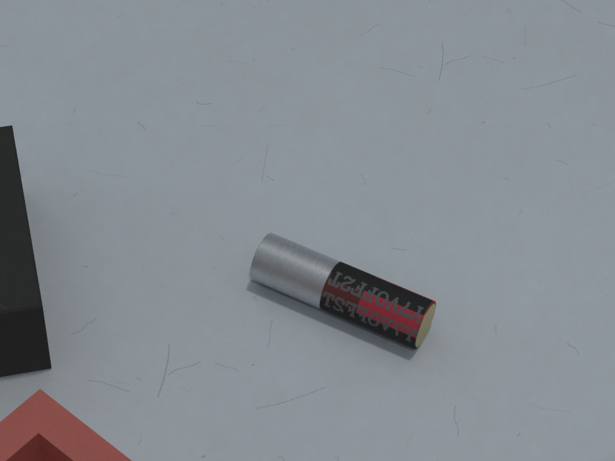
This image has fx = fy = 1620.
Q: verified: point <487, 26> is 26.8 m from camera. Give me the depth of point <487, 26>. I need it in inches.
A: That 26.8 m doesn't fit this picture. I'd estimate 26.8 inches.
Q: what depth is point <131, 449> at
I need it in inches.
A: 21.2 inches.
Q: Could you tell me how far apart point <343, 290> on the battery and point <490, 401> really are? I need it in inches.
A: 2.5 inches.
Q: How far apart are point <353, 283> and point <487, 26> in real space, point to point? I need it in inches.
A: 6.6 inches.
